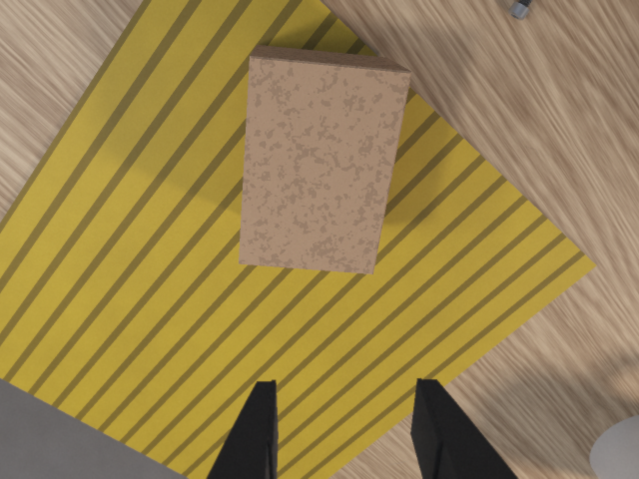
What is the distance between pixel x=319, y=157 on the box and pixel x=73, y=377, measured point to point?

0.261 m

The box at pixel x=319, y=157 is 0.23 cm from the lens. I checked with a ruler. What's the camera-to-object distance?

About 0.231 m, going by the photo. Is 0.23 cm a typo?

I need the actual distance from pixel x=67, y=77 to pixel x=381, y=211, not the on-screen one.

0.188 m

